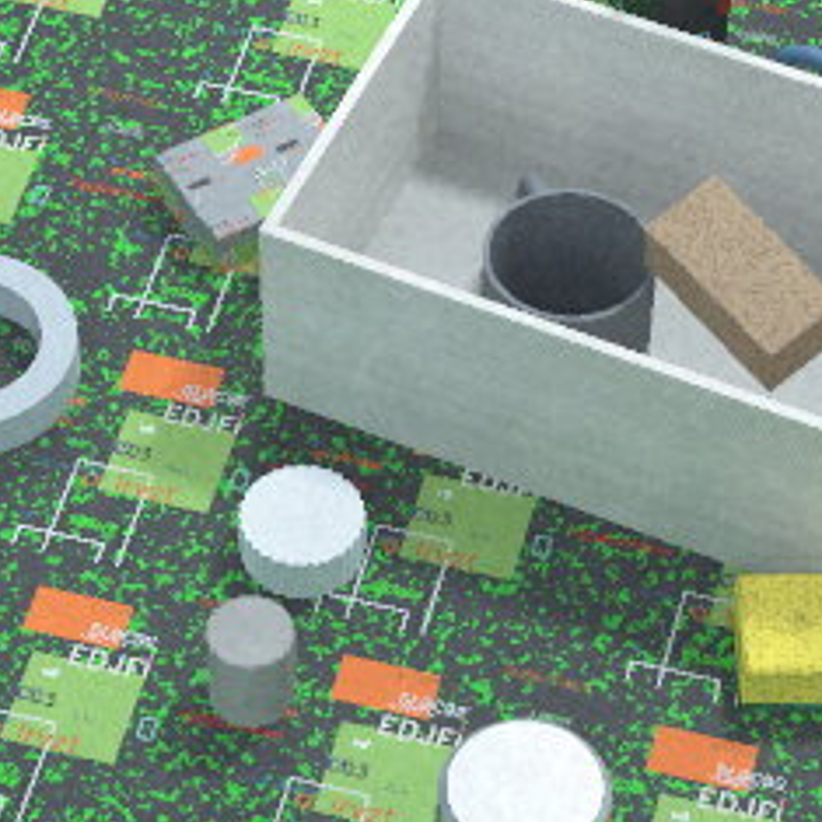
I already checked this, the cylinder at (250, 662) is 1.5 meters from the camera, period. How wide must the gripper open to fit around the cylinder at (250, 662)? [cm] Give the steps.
Distance from the camera: about 150.0 cm, as given
Endpoints: (208, 661), (295, 661)
Span in pixels = 295 - 208 = 87 px
Focal length: about 3760 px
Real span = distance from the camera * span in pixels / focal length = 150.0 * 87 / 3760 = 3.5 cm
